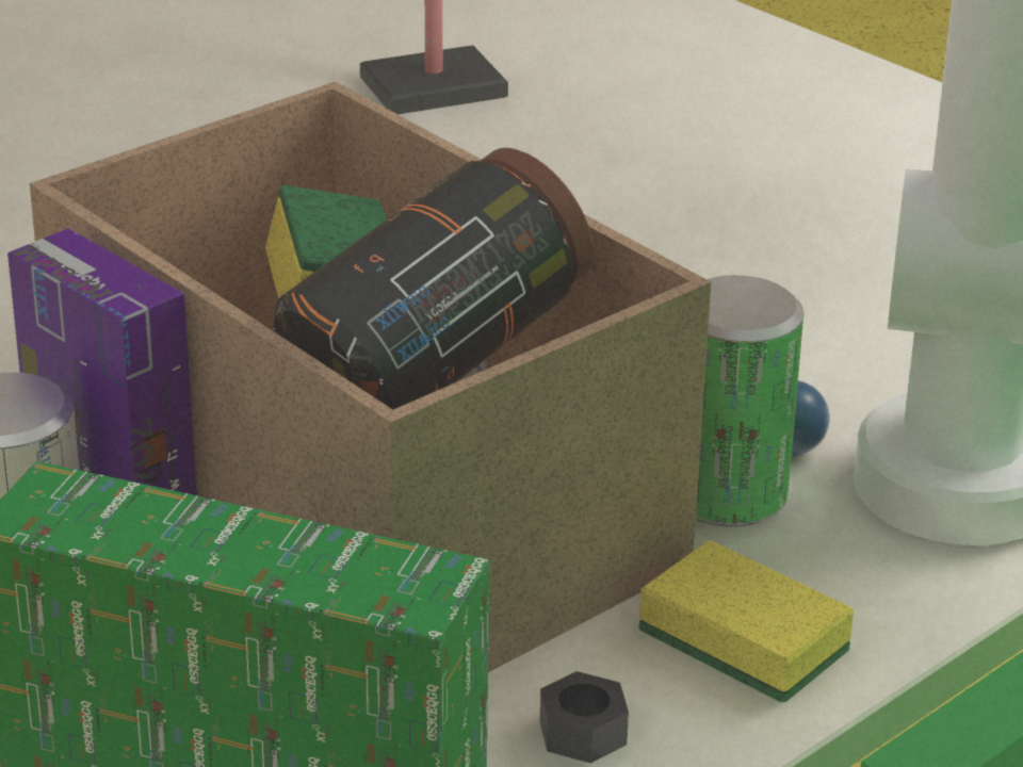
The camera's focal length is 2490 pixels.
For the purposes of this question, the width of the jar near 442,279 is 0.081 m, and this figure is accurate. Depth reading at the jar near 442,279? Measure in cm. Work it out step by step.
True size ≈ 8.1 cm (given)
Edge pixels: (390, 216), (490, 355)
Size in the image = √((490 - 390)² + (355 - 216)²) = 171 px
Depth = focal length × true size / size in the image = 2490 × 8.1 / 171 = 117.9 cm
